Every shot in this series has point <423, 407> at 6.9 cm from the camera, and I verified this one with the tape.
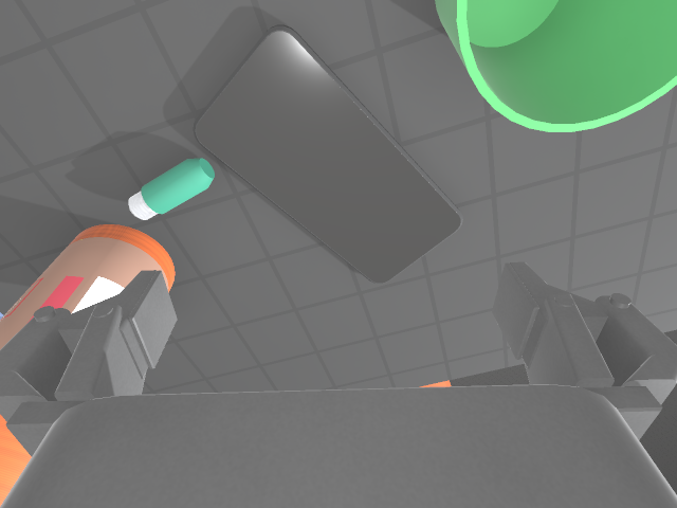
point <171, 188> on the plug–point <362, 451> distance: 19.3 cm
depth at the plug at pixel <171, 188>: 21.6 cm
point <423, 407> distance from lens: 6.9 cm
